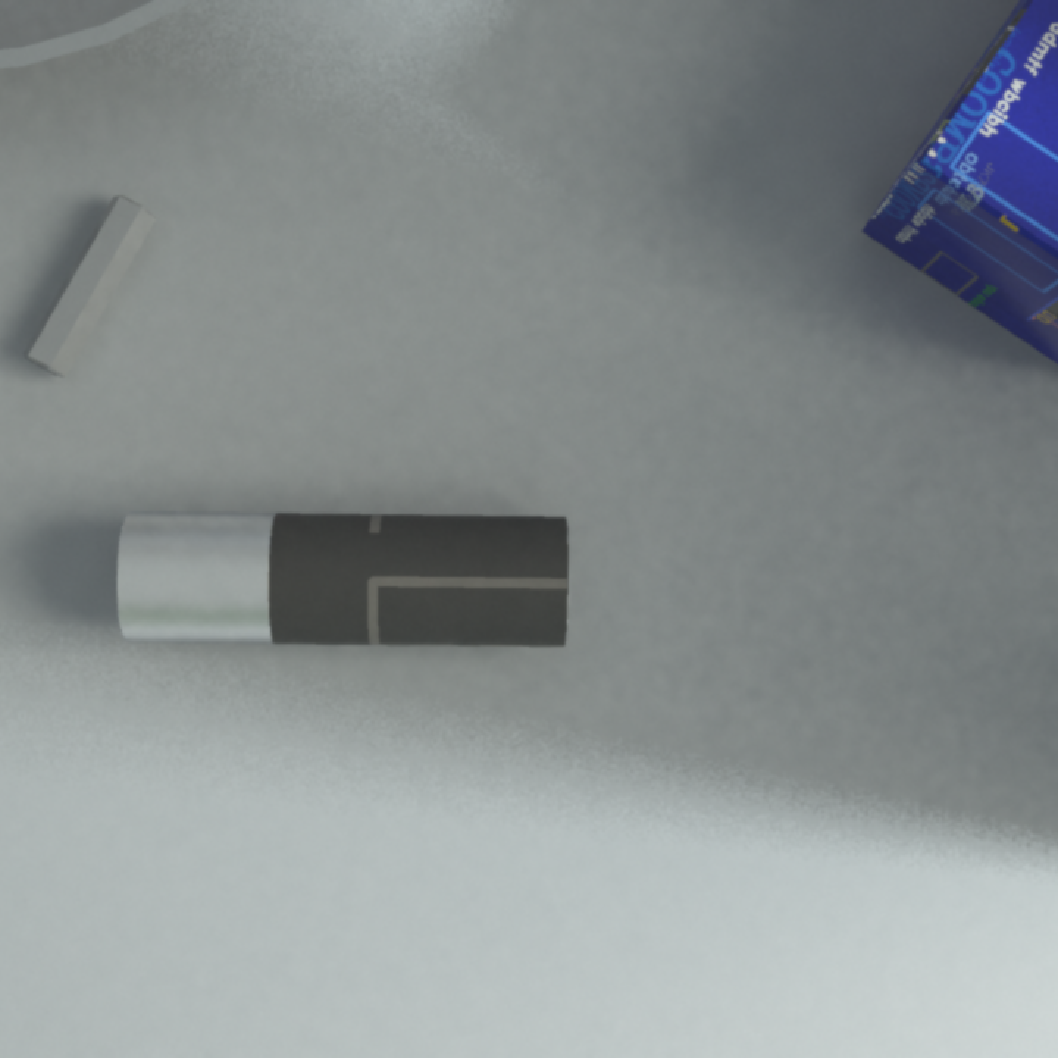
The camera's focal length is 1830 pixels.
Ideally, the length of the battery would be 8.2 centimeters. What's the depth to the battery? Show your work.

Physical size ≈ 7.0 cm
Edges: (116, 576), (569, 581)
Apparent size = √((569 − 116)² + (581 − 576)²) = 453 px
Distance = focal length × physical size / apparent size = 1830 × 7.0 / 453 = 28.3 cm
